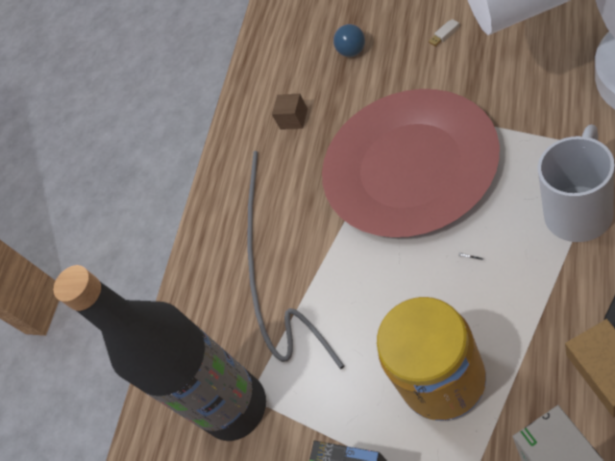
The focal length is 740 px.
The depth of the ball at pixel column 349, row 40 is 964 mm.
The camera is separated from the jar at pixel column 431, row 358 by 628 mm.
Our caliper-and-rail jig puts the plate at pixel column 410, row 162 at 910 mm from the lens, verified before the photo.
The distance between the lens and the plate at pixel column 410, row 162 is 910 mm.
